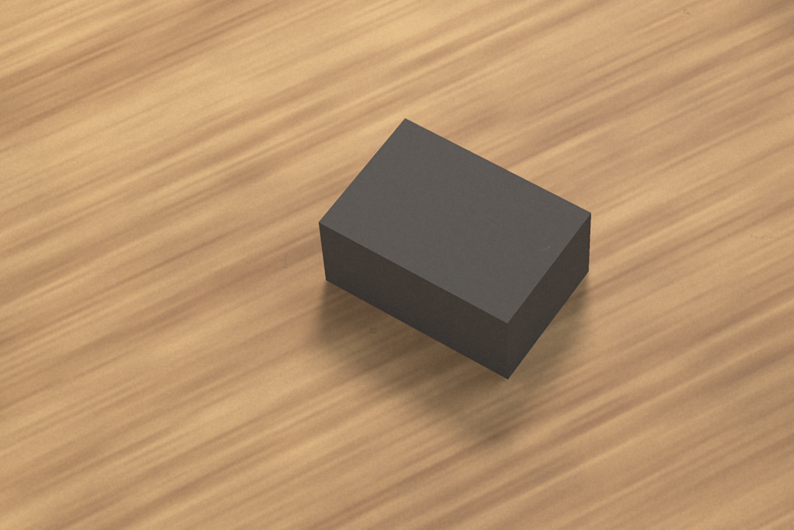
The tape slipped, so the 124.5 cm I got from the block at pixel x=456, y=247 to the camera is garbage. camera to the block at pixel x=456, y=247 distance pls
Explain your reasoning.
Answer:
Actual span ≈ 7.2 cm
Edges: (348, 186), (564, 304)
Span in pixels = √((564 − 348)² + (304 − 186)²) = 246 px
Focal length ≈ 2320 px
Distance from the camera = focal length × actual span ÷ span in pixels = 2320 × 7.2 ÷ 246 = 67.9 cm
